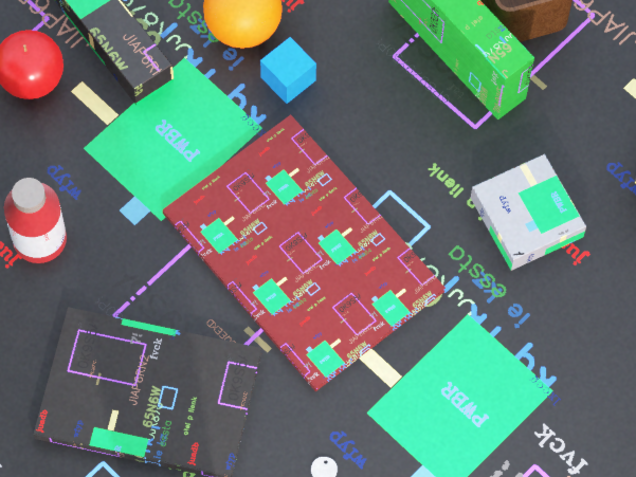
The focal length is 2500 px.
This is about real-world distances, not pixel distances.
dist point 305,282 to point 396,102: 0.21 m.
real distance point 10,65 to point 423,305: 0.46 m.
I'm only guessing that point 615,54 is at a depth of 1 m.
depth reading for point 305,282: 2.36 m.
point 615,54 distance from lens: 2.46 m.
